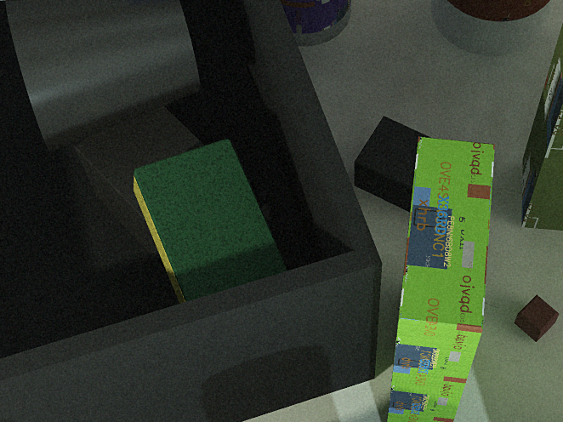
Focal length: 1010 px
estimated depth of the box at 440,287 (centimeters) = 44.3
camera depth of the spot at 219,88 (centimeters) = 72.7
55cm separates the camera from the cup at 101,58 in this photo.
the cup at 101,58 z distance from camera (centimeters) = 55
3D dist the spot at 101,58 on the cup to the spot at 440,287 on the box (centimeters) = 23.6
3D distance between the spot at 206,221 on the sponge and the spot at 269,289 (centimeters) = 10.8
